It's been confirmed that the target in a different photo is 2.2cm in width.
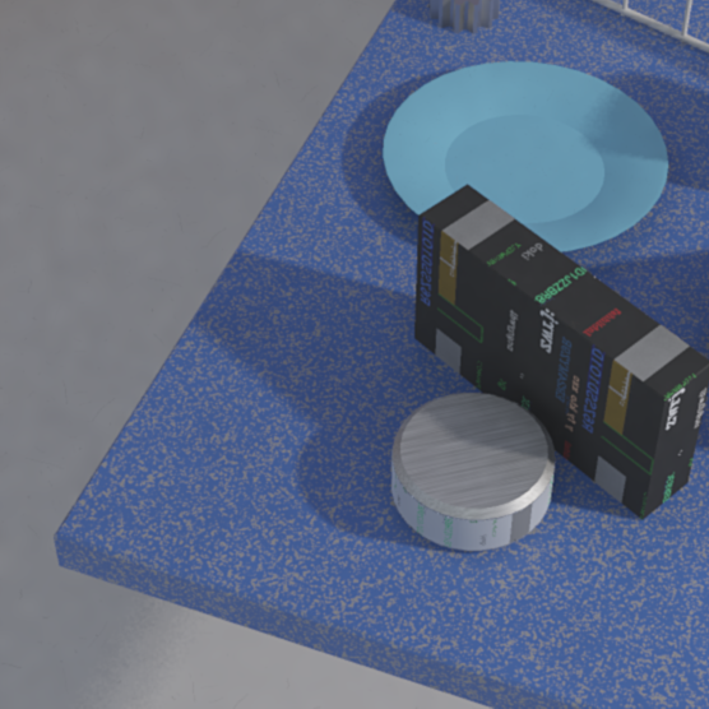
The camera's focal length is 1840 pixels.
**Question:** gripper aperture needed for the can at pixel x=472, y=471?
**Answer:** 8.3cm

